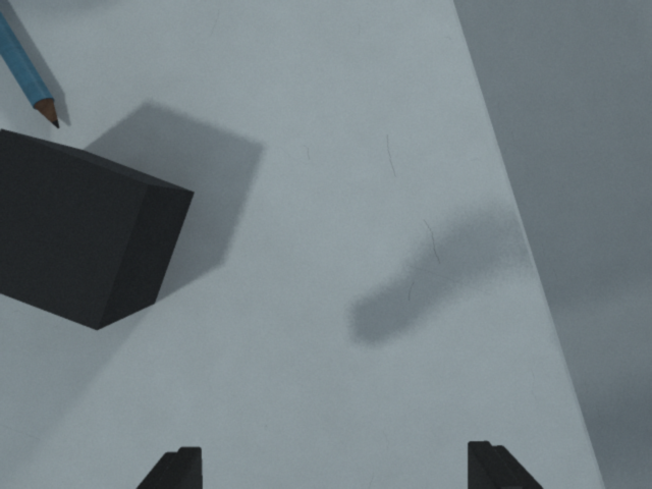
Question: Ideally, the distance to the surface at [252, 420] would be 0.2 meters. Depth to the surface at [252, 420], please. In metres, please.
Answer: Roughly 0.211 meters

